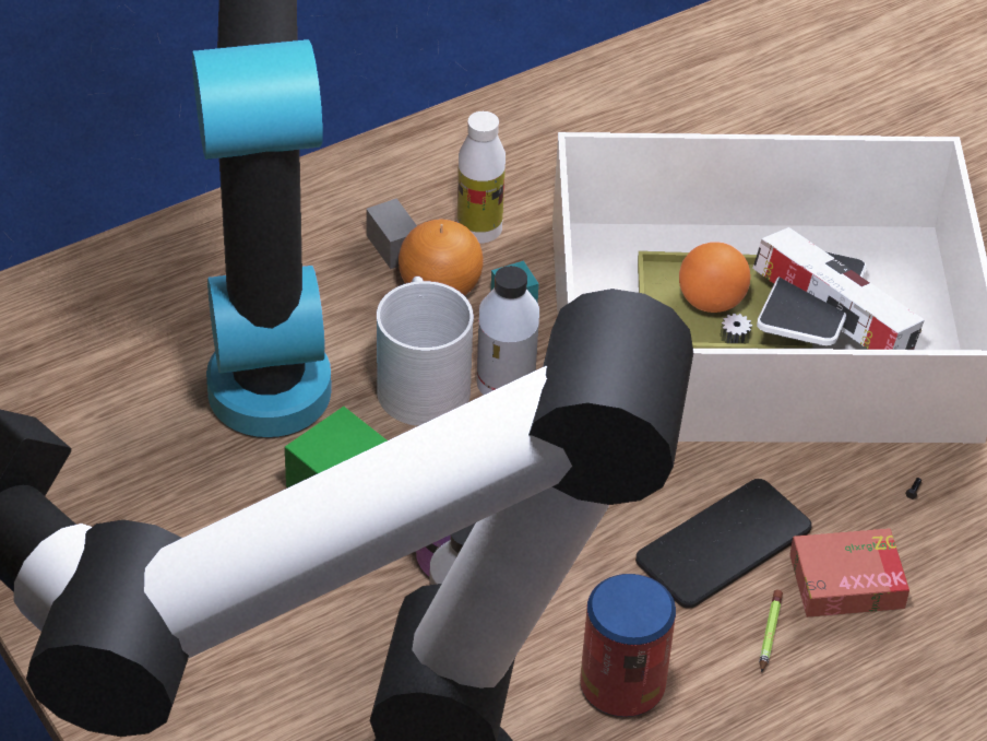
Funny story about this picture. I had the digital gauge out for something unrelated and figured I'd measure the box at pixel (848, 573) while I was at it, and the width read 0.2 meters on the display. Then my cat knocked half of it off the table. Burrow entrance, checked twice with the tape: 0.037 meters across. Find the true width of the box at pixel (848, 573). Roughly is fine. 0.2 meters.
